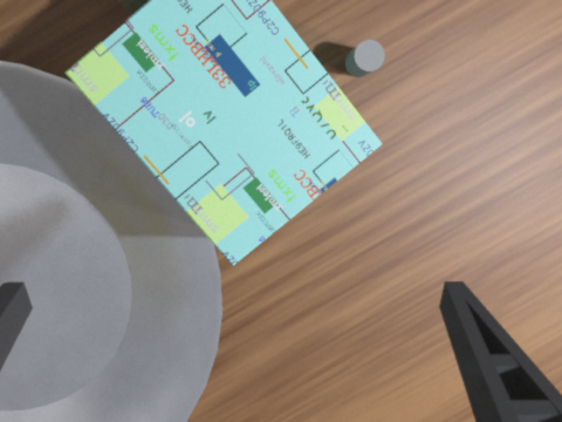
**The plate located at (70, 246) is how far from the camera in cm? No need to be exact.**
approx. 29 centimetres

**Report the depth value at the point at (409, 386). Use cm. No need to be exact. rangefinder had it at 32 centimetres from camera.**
32 centimetres

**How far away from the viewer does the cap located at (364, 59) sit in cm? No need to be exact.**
approx. 26 centimetres

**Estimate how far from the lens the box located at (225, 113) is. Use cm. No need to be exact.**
approx. 21 centimetres

